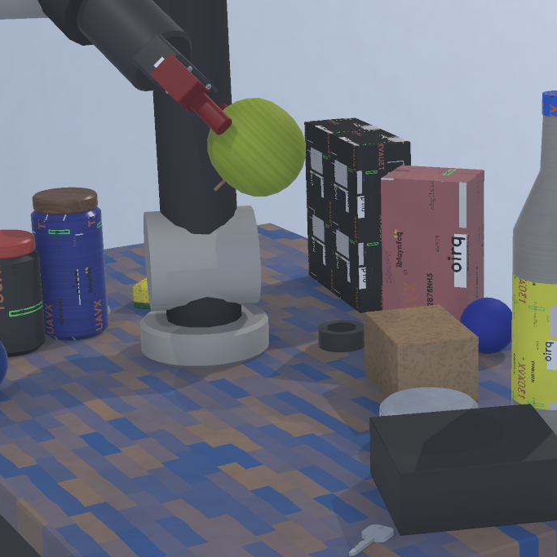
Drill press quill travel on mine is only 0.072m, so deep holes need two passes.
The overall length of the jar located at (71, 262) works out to 0.16m.
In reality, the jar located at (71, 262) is 0.07m wide.
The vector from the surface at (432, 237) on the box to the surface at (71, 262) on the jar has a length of 0.37m.
